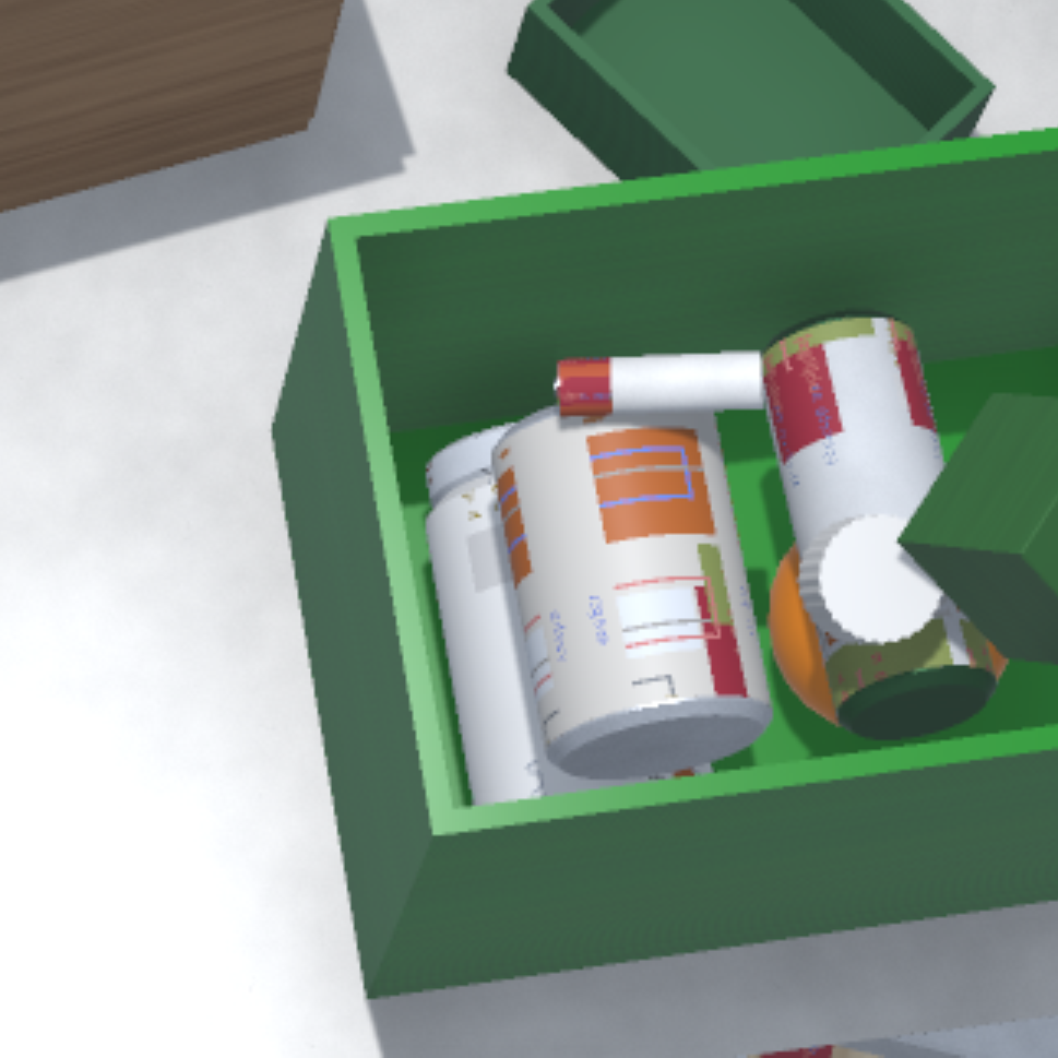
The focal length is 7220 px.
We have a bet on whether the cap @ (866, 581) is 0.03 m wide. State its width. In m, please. 0.04 m
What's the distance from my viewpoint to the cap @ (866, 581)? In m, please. 2.28 m
